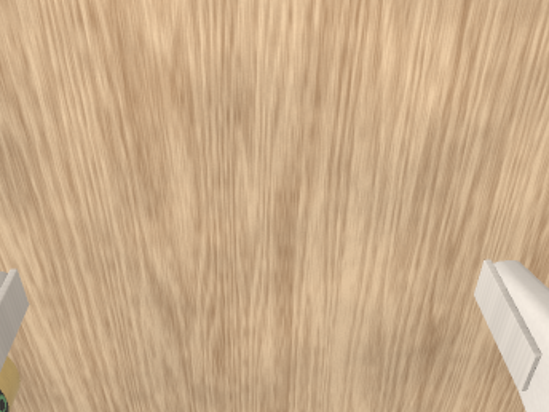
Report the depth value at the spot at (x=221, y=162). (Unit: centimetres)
It's about 19.8 cm away.
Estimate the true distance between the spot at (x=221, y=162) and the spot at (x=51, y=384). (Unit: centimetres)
They're about 15.3 cm apart.
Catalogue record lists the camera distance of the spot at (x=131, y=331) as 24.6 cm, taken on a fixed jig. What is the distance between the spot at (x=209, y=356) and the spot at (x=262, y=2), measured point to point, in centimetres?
16.2 cm
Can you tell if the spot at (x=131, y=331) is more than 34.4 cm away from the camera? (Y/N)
N
